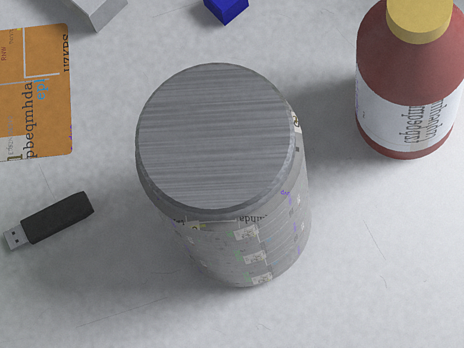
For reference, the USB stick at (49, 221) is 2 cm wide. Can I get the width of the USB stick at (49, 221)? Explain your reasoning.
Actual size = 2.0 cm (given)
So the width is 2.0 cm.
